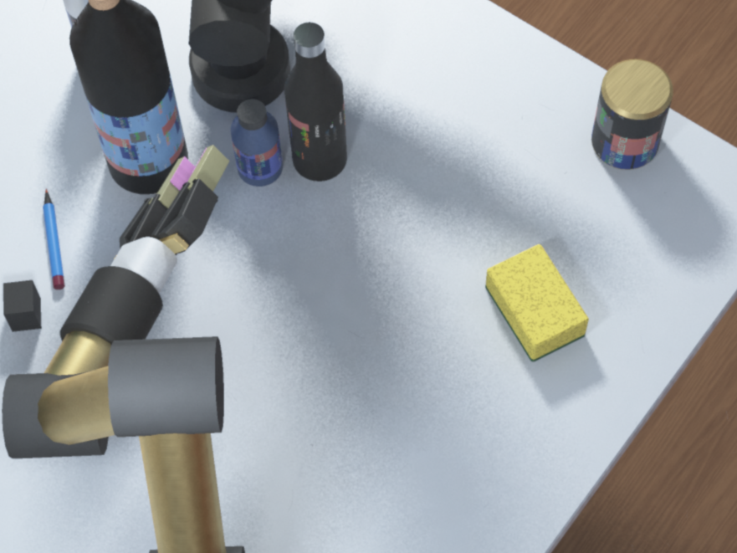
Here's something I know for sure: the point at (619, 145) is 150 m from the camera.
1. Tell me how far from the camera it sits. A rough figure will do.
About 1.7 m, going by the photo. Is 150 m a typo?
